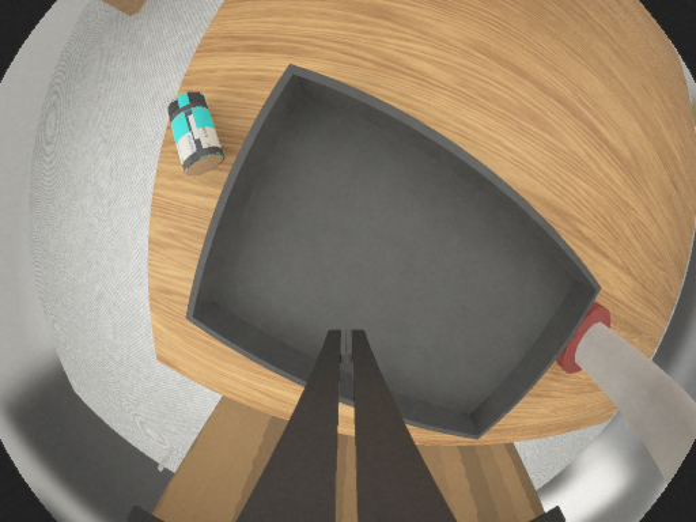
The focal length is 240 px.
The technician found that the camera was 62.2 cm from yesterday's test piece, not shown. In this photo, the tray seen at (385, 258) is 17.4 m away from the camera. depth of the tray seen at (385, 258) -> It looks closer to 17.4 cm, so I'd double-check that 17.4 m.
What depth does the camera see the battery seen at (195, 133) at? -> About 13 cm.
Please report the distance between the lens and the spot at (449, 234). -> About 16.7 cm.
